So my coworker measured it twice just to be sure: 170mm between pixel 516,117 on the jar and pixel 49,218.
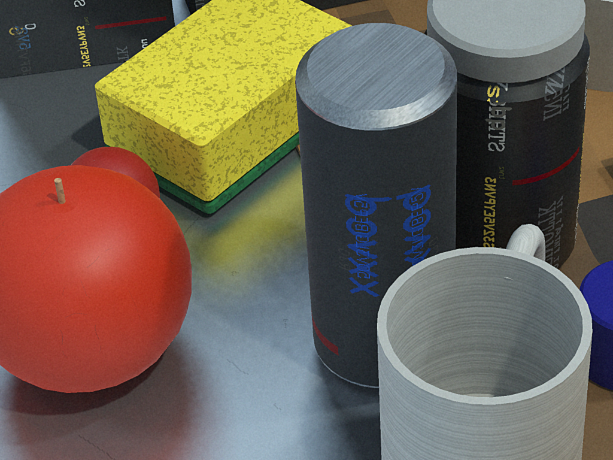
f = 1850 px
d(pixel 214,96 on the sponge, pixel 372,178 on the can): 159mm
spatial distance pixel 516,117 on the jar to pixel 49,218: 170mm
